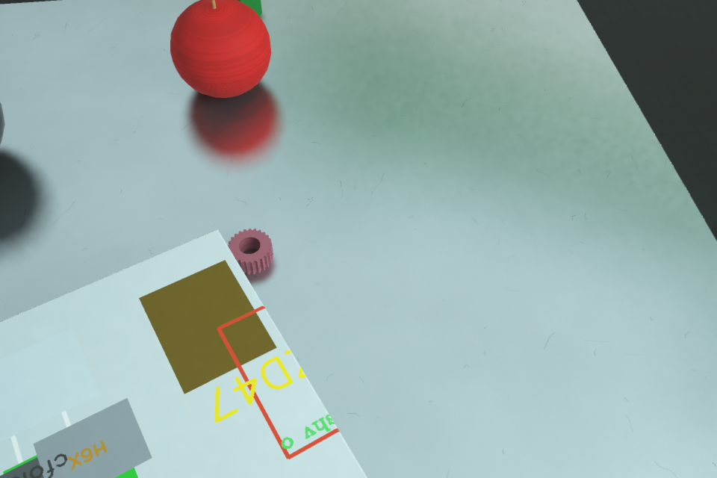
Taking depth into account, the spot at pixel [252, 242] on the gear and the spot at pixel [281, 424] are 0.141 meters apart.
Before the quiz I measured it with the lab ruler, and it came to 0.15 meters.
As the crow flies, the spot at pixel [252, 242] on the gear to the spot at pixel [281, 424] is 0.15 meters.
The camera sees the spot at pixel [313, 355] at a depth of 0.364 meters.
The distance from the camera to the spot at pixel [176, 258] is 0.327 meters.
